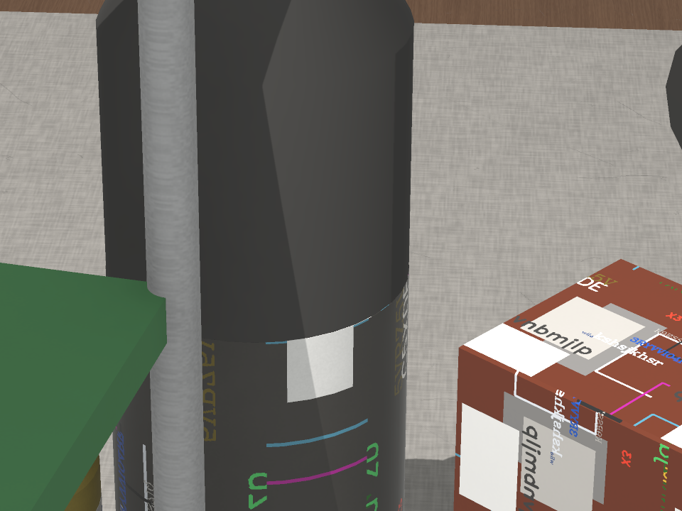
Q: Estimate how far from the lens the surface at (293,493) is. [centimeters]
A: The surface at (293,493) has a depth from the camera of 75.7 centimetres.
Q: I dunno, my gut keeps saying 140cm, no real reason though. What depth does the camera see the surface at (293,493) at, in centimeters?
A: Along the camera's viewing axis, the surface at (293,493) is 75.7 centimetres out.
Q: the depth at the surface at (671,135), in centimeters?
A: The surface at (671,135) has a depth from the camera of 120.4 centimetres.
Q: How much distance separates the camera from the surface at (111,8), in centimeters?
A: The camera is separated from the surface at (111,8) by 72 centimetres.
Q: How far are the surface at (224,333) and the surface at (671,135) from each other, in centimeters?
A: The surface at (224,333) and the surface at (671,135) are 51.3 centimetres apart.
